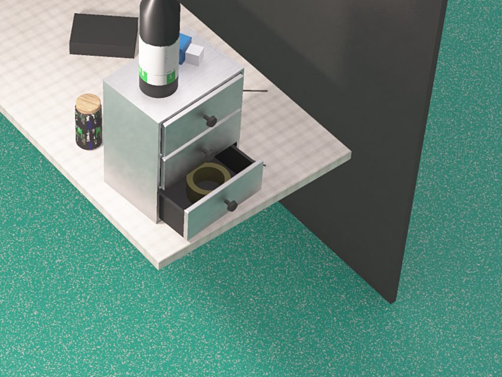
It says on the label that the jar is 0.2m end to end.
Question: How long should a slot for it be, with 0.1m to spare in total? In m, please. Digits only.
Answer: 0.3

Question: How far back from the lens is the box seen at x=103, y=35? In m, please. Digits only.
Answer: 6.32

